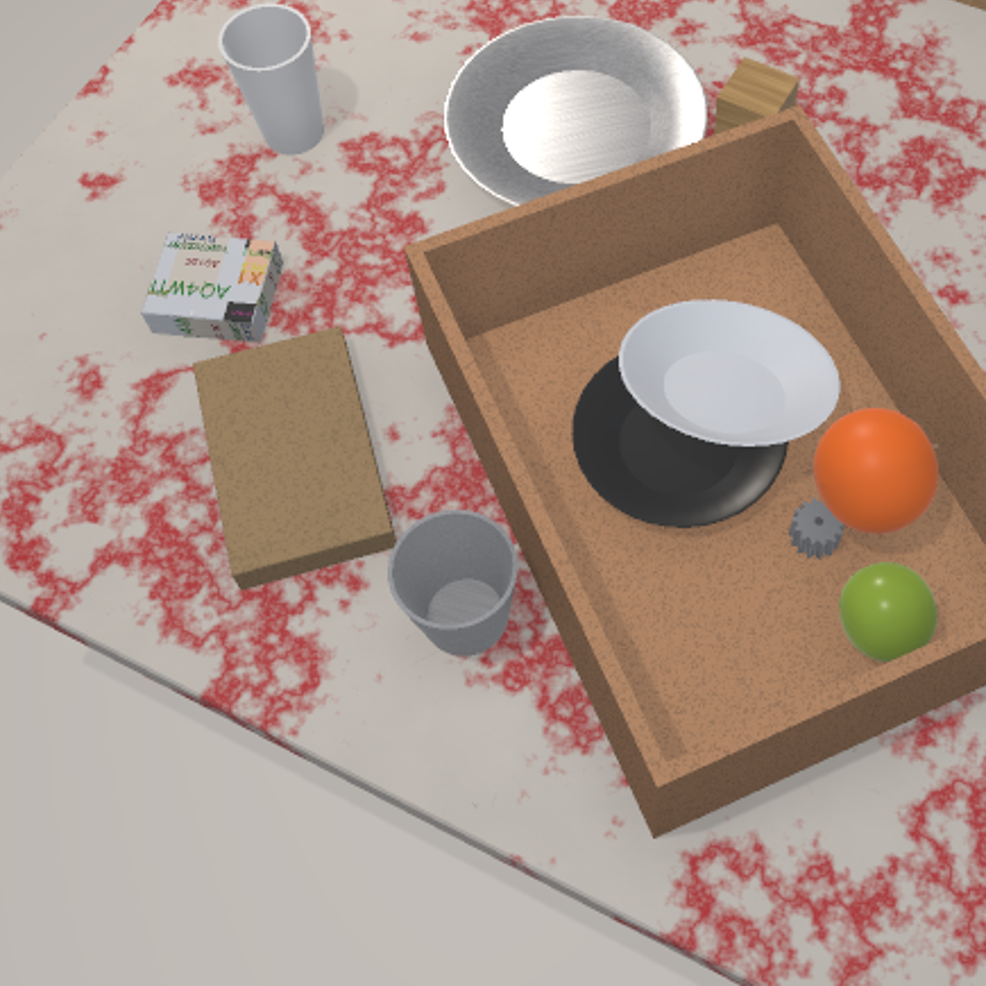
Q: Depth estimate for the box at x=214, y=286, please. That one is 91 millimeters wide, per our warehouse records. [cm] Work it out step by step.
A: Actual span = 9.1 cm, as given
Edges: (153, 281), (273, 292)
Span in the image = √((273 − 153)² + (292 − 281)²) = 121 px
Focal length ≈ 1370 px
Depth = focal length × actual span / span in the image = 1370 × 9.1 / 121 = 103.0 cm
